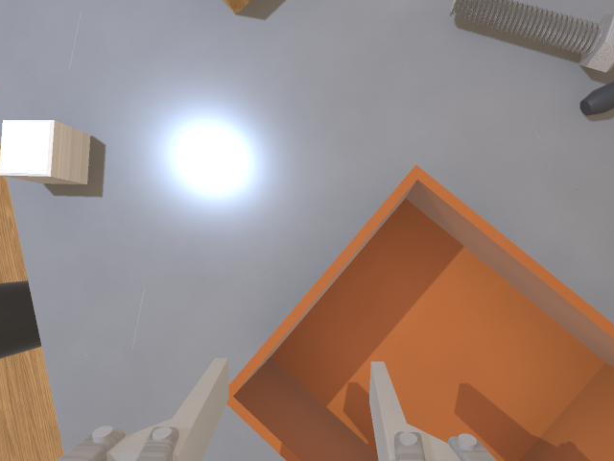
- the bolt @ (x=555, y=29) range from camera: 20cm
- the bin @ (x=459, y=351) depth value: 21cm
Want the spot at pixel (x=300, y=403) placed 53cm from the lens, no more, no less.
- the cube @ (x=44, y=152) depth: 23cm
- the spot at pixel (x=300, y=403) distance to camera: 21cm
